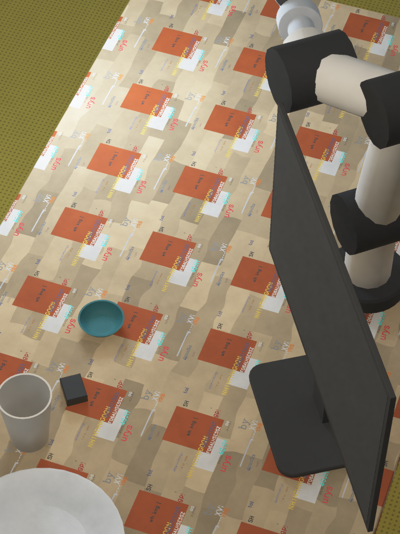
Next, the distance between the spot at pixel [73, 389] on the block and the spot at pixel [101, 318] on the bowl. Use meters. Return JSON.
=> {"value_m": 0.16}
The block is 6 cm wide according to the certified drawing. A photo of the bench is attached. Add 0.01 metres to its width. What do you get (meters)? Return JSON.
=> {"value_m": 0.07}
